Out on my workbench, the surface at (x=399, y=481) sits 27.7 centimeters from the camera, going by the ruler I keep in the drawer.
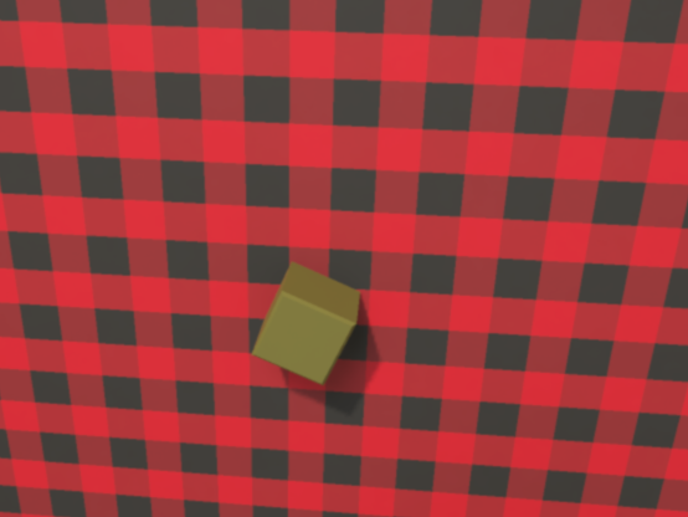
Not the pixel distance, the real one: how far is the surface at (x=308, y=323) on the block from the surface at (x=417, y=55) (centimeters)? 8.4 centimeters
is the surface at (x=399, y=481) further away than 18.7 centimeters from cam Yes
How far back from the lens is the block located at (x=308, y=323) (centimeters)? Depth: 22.7 centimeters.
